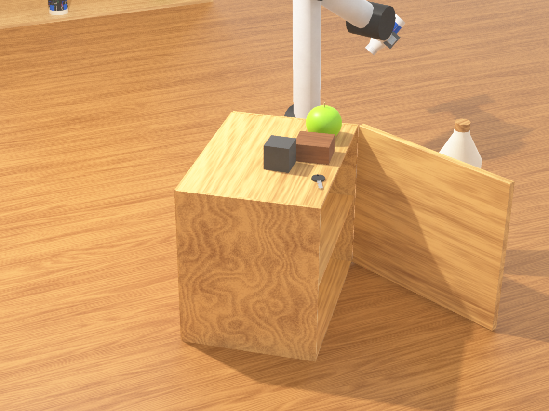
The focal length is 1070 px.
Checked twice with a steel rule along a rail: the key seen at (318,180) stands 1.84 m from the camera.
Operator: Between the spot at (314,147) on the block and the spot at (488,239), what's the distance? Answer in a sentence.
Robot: The direct distance between the spot at (314,147) on the block and the spot at (488,239) works out to 0.35 m.
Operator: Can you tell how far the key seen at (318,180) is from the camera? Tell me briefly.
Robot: The depth of the key seen at (318,180) is 1.84 m.
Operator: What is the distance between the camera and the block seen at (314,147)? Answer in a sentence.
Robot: The camera sees the block seen at (314,147) at a depth of 1.89 m.
